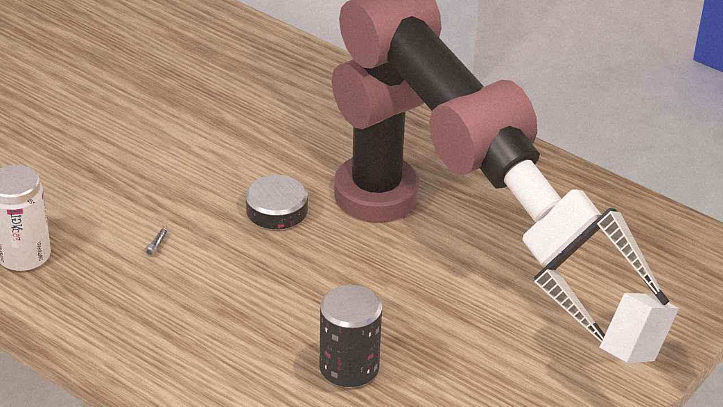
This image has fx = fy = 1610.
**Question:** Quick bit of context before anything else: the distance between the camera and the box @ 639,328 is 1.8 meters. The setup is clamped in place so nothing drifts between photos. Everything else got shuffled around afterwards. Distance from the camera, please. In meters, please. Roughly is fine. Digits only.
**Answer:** 1.8

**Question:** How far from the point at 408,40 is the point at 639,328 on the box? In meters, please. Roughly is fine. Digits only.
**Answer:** 0.5

